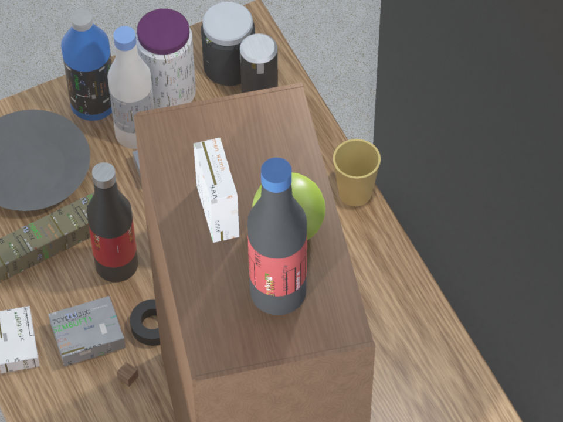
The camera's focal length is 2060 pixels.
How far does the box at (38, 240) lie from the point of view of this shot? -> 2.84 metres
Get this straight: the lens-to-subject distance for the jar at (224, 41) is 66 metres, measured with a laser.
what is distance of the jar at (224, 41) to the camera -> That 66 metres doesn't fit this picture. I'd estimate 2.93 metres.
